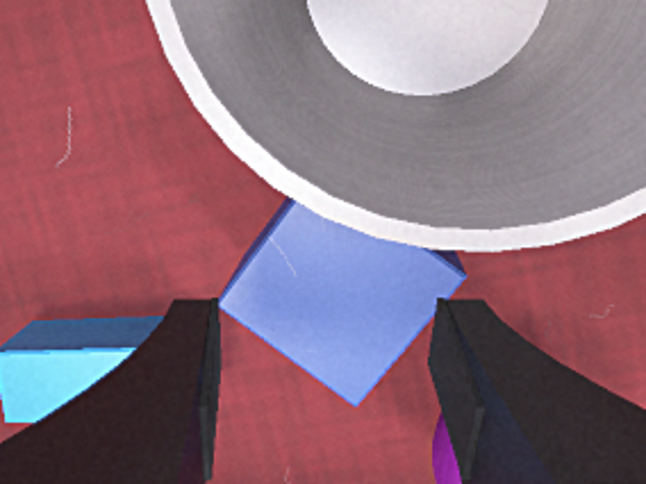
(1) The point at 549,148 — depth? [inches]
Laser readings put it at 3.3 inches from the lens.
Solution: 3.3
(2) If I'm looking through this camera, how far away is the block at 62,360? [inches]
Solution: 4.9
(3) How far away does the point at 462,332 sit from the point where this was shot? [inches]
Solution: 3.1
